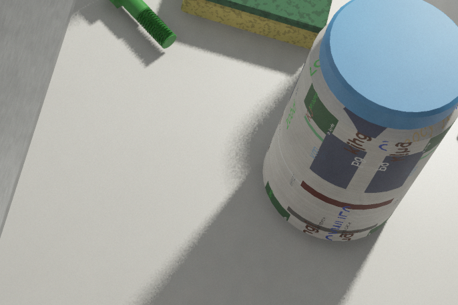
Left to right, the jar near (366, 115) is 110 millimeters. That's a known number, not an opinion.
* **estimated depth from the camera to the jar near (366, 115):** 784 millimeters
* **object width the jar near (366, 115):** 110 millimeters
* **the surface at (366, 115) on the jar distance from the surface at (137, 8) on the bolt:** 287 millimeters
